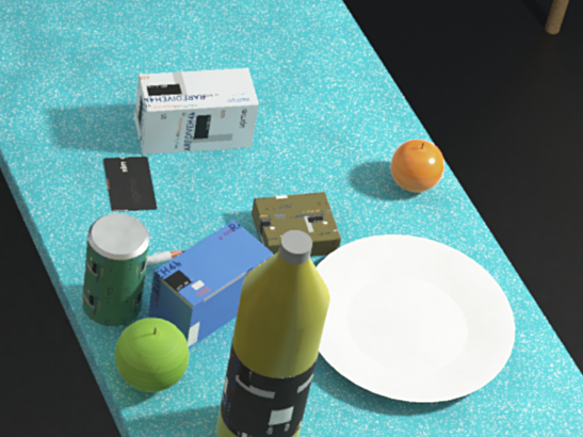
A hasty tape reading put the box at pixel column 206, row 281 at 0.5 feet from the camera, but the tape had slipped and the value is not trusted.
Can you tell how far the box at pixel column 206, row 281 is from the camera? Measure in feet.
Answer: 6.8 feet
